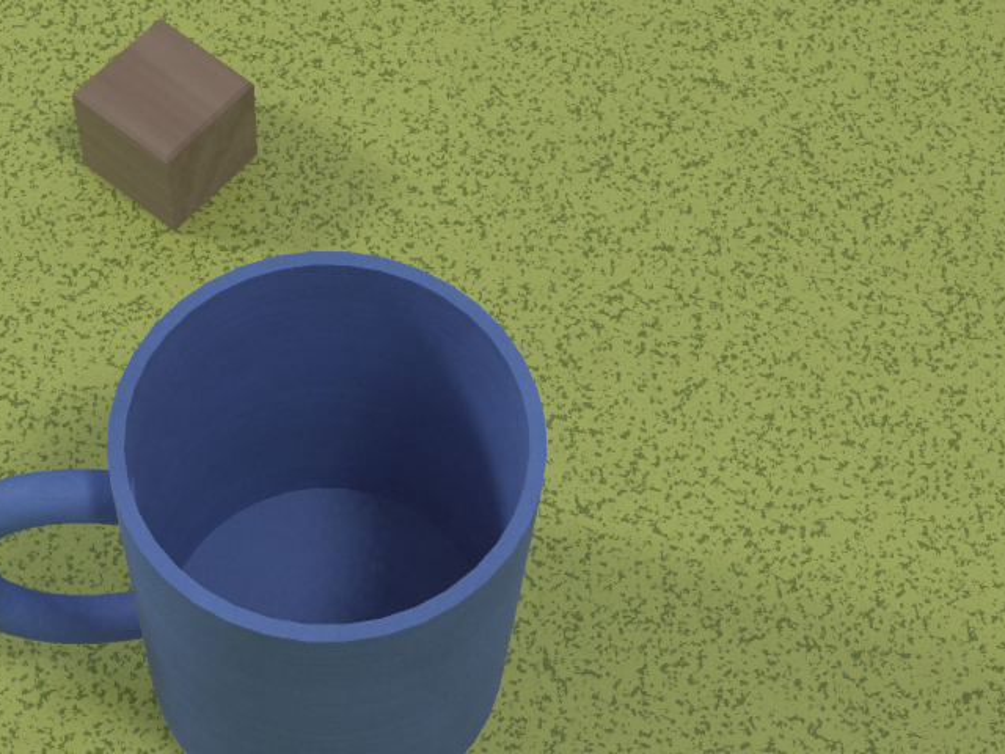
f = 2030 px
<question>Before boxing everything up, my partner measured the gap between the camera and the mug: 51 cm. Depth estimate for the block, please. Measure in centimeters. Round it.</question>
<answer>It's 53 cm away.</answer>
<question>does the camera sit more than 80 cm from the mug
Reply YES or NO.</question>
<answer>NO</answer>
